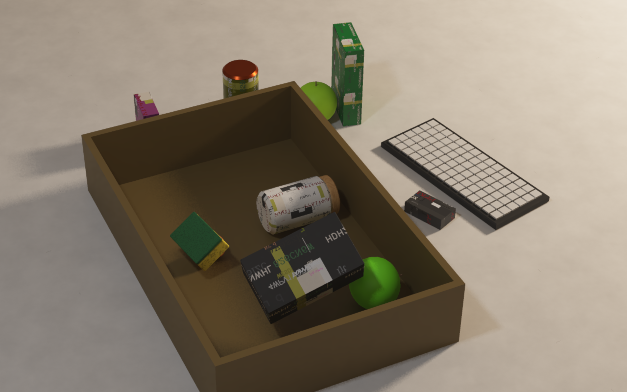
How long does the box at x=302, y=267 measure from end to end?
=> Around 0.17 m
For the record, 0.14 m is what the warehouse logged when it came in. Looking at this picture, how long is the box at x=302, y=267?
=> 0.14 m
